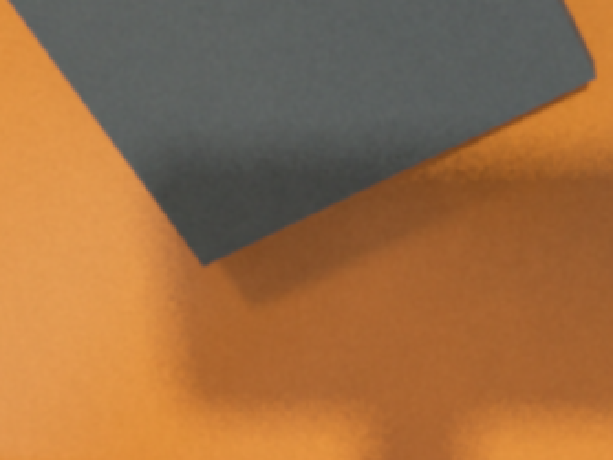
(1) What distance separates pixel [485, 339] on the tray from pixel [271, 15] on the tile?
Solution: 2 in
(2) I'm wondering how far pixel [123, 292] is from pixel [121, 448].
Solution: 1 in
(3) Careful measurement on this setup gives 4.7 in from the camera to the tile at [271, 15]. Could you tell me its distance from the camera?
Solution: 4.7 in
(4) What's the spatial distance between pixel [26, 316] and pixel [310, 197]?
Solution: 1.8 in
